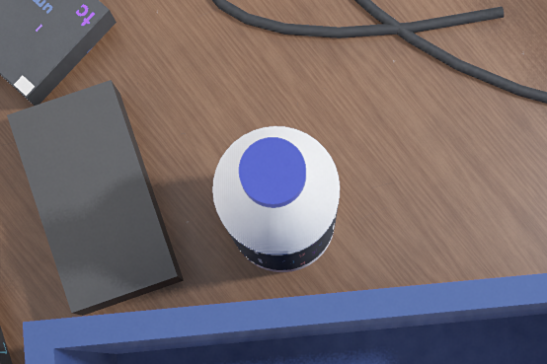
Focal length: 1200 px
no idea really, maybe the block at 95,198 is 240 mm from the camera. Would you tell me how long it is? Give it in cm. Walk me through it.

Distance ≈ 67.6 cm
Endpoints: (60, 96), (128, 299)
Size in pixels = sqrt((128 - 60)^2 + (299 - 96)^2) = 214 px
True size = distance * size in pixels / focal length = 67.6 * 214 / 1200 = 12.1 cm
